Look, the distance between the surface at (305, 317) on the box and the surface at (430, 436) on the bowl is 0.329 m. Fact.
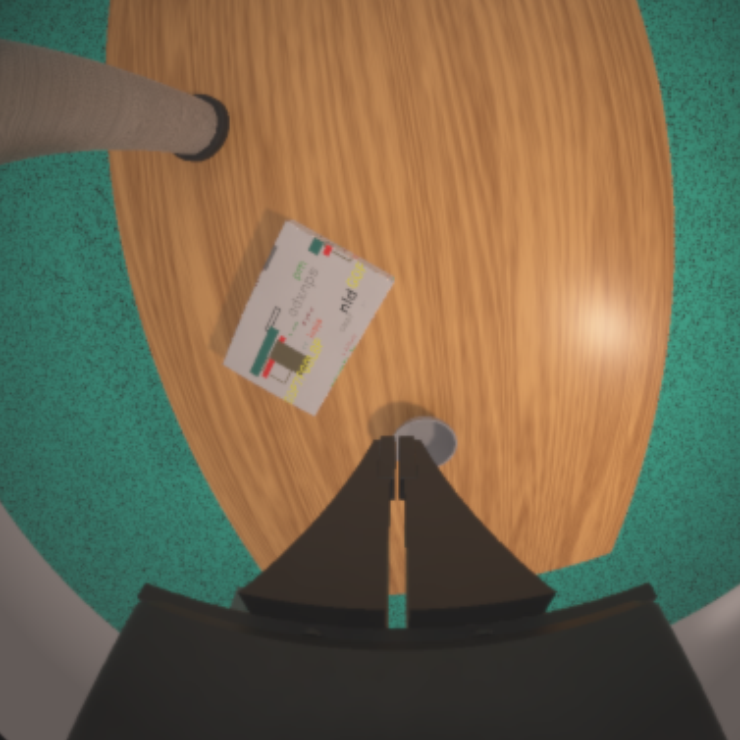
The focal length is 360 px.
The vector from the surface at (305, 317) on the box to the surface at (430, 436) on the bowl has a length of 0.329 m.
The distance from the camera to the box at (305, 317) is 0.563 m.
